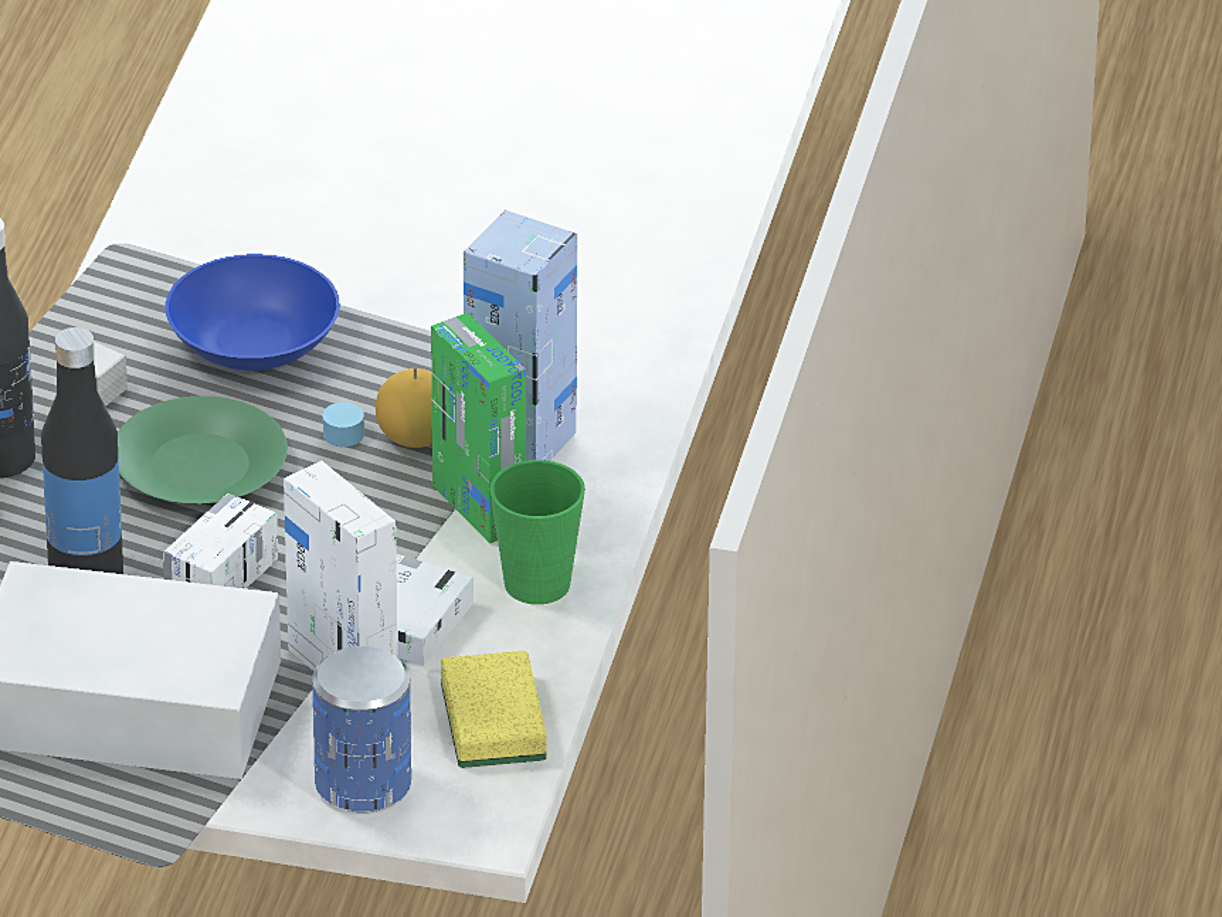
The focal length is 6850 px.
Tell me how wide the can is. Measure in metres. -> 0.07m
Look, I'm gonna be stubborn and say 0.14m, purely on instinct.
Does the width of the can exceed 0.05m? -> yes
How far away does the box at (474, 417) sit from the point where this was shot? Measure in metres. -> 5.42m
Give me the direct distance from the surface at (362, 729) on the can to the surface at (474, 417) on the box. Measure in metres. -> 0.36m
